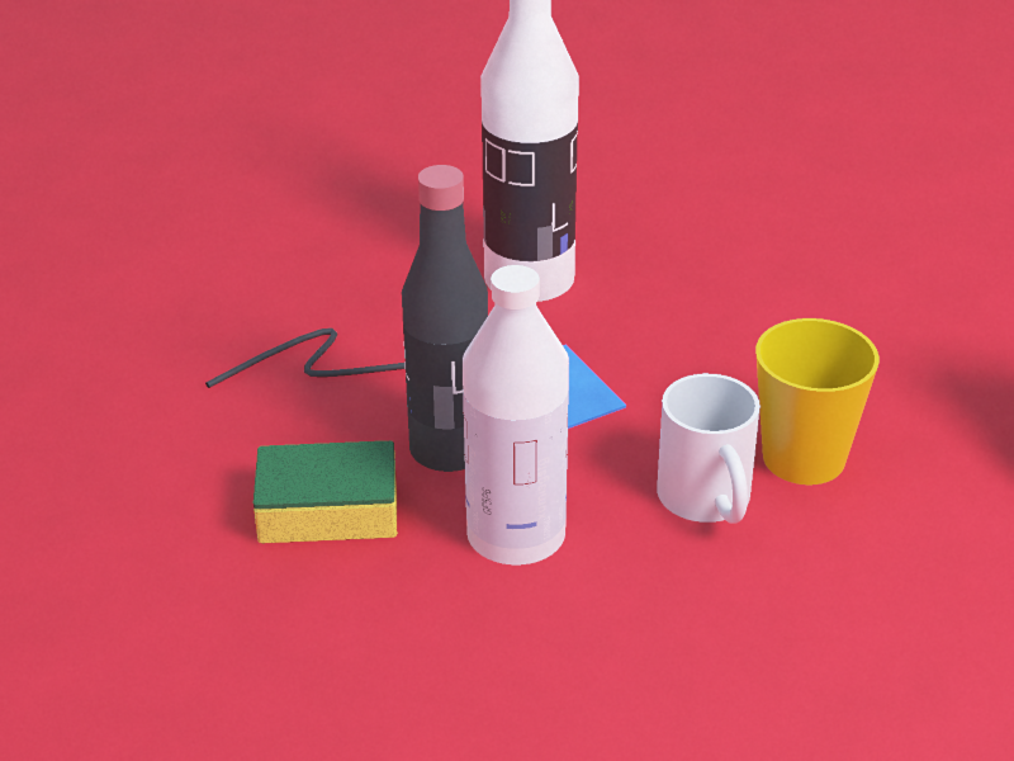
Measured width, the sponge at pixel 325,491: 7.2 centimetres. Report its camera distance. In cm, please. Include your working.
Real size ~ 7.2 cm, as given
Opposite edges: (254, 494), (396, 488)
Size in the image = sqrt((396 - 254)**2 + (494 - 488)**2) = 142 px
Focal length ~ 1750 px
Depth = focal length * real size / size in the image = 1750 * 7.2 / 142 = 88.7 cm
